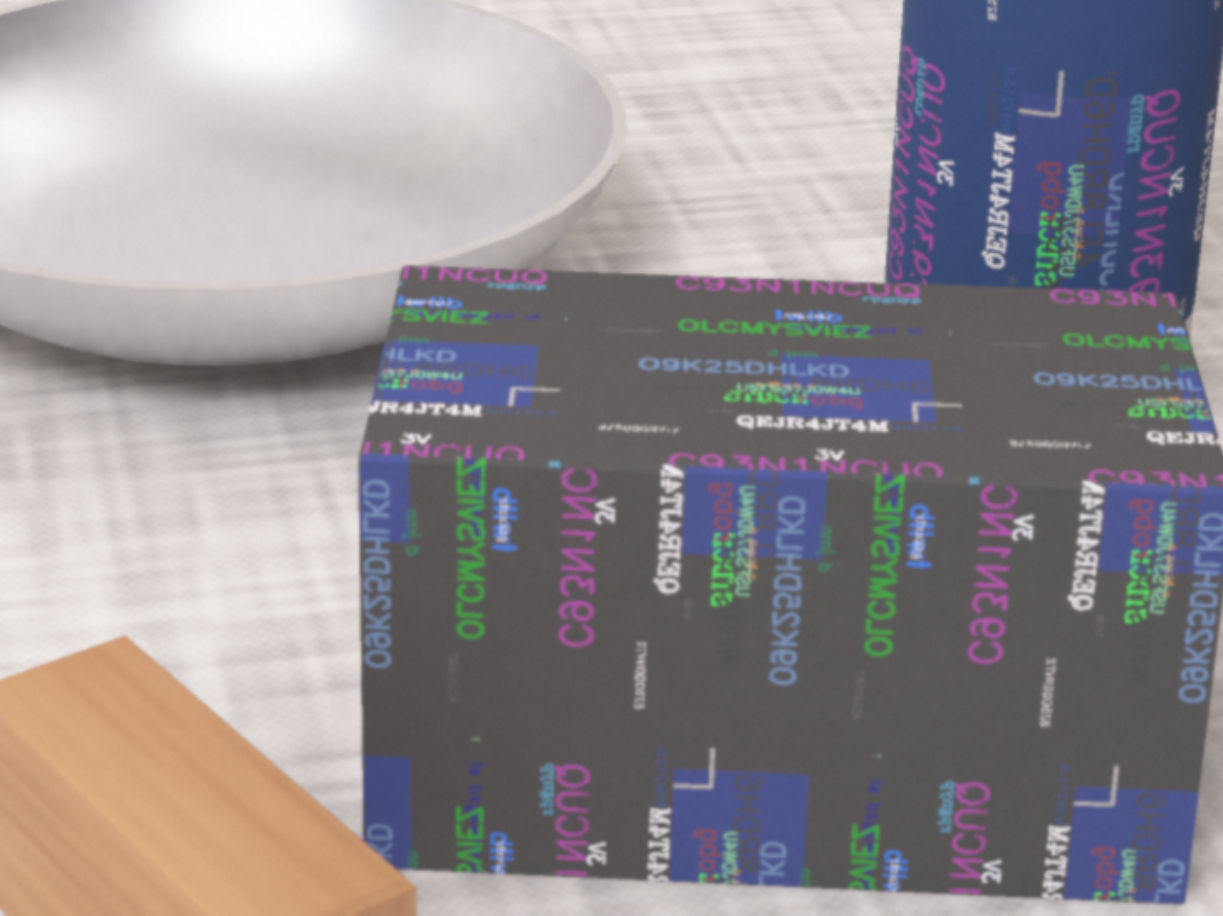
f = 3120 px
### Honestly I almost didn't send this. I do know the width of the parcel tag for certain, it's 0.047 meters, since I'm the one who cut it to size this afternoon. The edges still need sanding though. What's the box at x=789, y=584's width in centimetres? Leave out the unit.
13.1

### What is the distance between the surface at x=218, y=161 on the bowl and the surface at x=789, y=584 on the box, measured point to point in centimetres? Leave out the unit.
30.2

